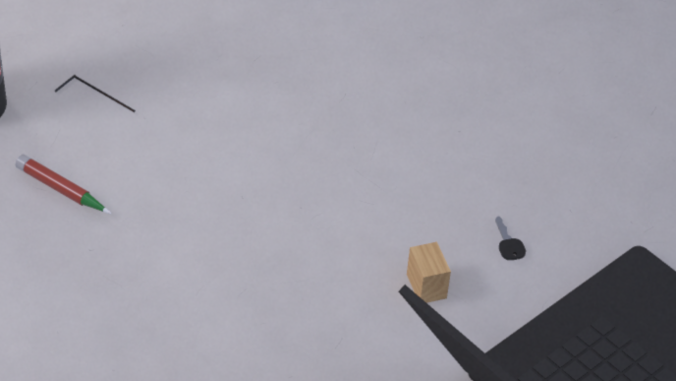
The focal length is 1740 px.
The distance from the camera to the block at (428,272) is 5.2 ft.
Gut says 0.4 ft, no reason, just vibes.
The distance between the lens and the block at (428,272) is 5.2 ft.
